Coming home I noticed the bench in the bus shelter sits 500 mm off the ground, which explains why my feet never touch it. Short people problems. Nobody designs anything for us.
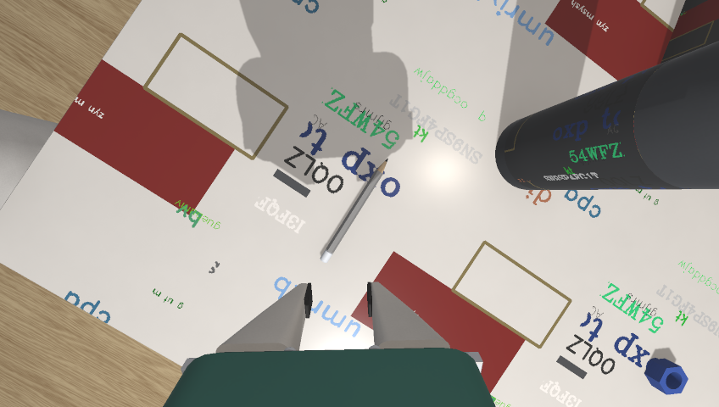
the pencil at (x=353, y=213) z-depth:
247 mm
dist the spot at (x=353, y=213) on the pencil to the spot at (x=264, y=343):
139 mm
